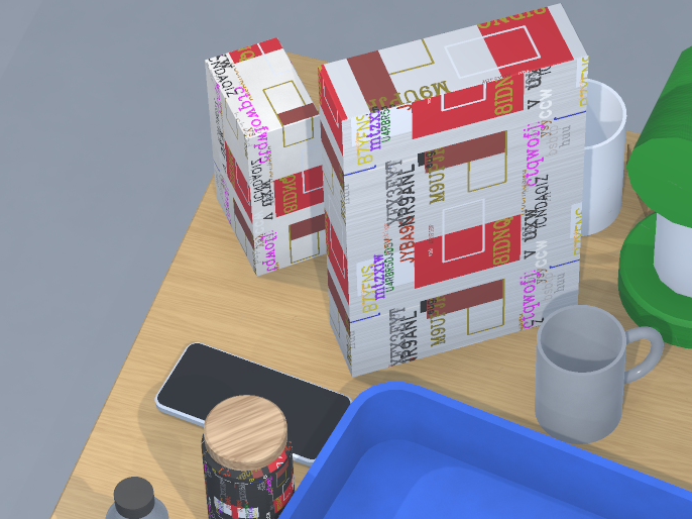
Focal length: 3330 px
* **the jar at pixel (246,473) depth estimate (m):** 2.5
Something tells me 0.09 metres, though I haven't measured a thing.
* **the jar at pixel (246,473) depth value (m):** 2.5
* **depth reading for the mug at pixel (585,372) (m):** 2.69
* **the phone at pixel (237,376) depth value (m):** 2.69
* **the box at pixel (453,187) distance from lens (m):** 2.56
